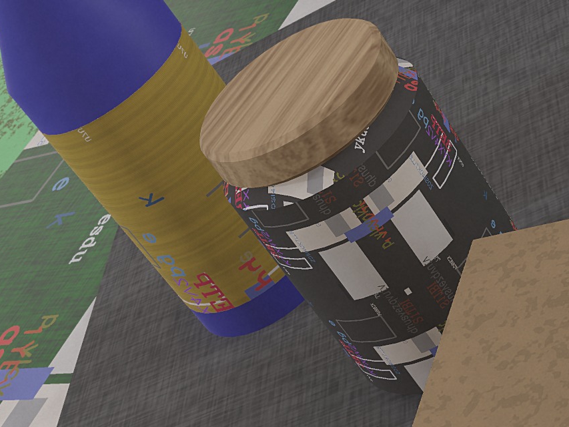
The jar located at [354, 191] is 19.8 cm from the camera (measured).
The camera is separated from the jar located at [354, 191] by 19.8 cm.
